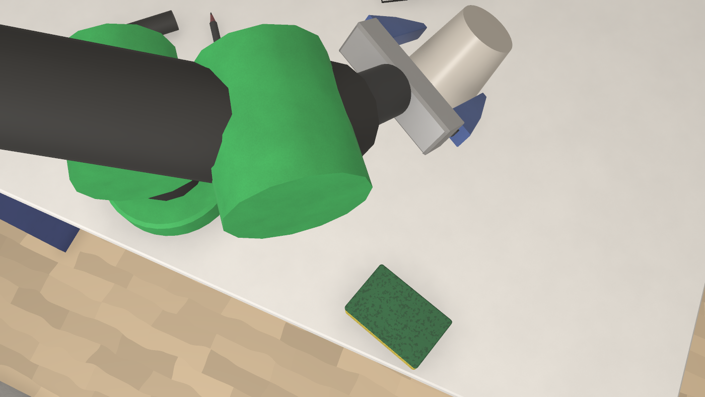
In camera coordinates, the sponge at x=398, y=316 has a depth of 0.58m.
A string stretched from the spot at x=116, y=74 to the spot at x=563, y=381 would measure 0.49m.
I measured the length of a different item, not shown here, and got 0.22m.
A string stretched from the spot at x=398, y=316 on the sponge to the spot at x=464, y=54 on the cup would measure 0.27m.
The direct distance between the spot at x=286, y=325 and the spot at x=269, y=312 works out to 0.89m.
